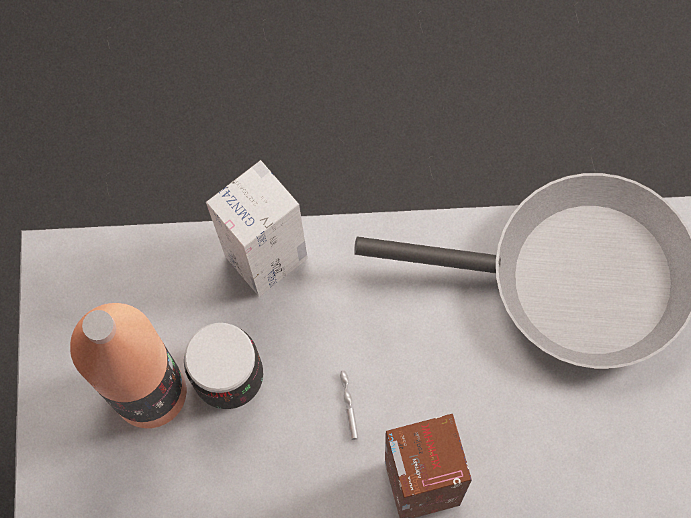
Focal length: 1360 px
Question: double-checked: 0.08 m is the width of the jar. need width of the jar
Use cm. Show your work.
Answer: Actual size = 8.0 cm, as given
So the width is 8.0 cm.
